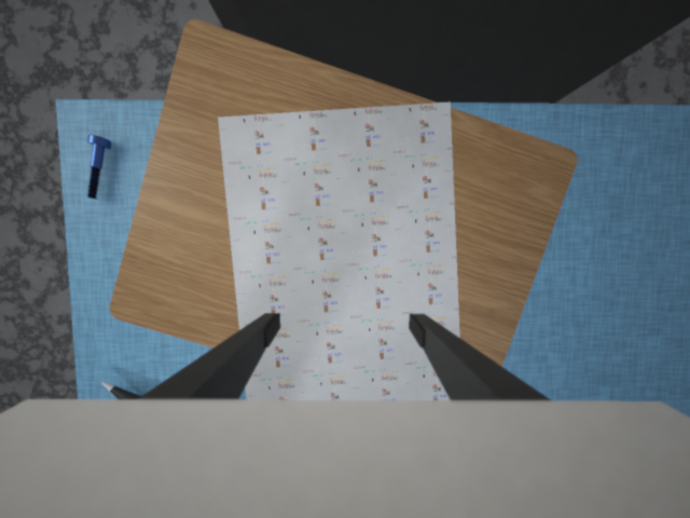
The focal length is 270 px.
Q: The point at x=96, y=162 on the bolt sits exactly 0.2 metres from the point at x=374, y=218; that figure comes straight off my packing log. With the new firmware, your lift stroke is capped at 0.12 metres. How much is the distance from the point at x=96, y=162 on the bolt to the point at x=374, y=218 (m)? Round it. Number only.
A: 0.2
